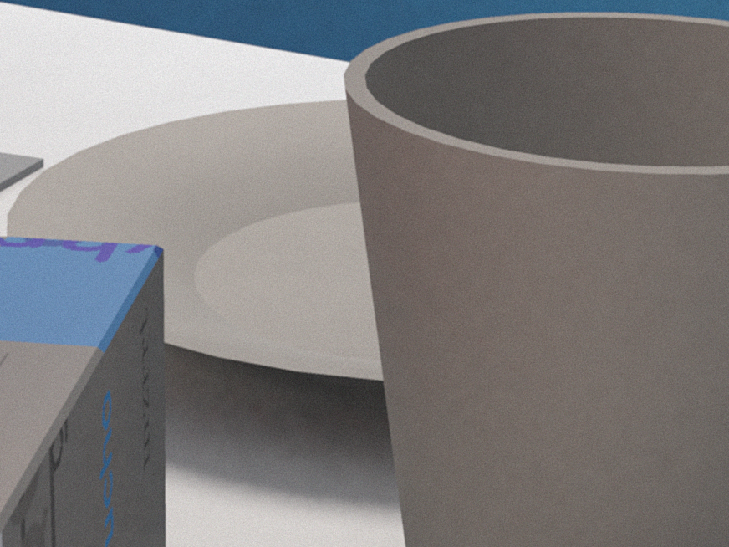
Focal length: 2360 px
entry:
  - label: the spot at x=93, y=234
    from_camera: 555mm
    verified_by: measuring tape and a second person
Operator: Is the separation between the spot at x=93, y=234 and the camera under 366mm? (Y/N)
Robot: N
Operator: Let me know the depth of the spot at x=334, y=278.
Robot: 559mm
